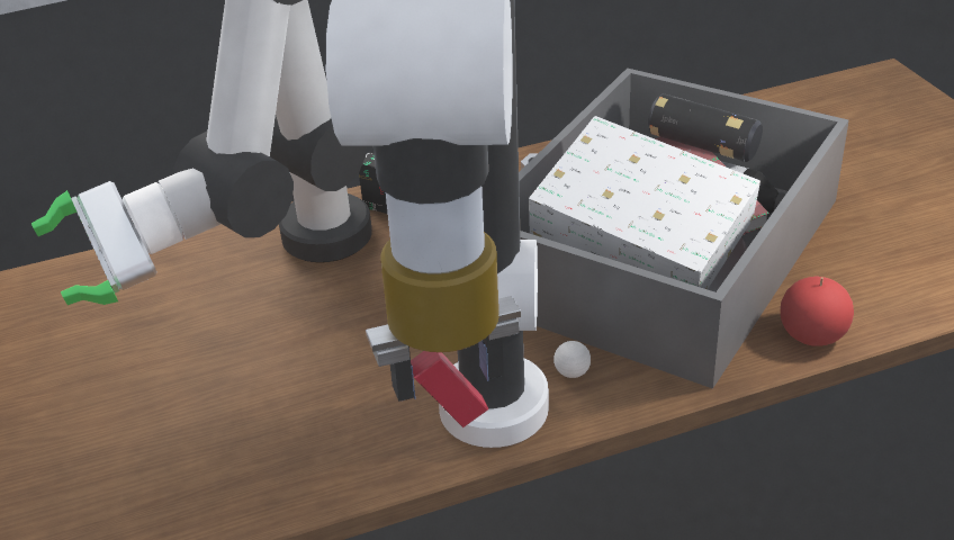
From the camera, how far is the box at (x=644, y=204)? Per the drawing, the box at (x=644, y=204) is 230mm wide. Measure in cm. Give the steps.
Physical size ≈ 23.0 cm, as given
Endpoints: (551, 170), (736, 242)
Size in the image = sqrt((736 - 551)^2 + (242 - 170)^2) = 199 px
Focal length ≈ 1180 px
Distance = focal length * physical size / size in the image = 1180 * 23.0 / 199 = 136.4 cm
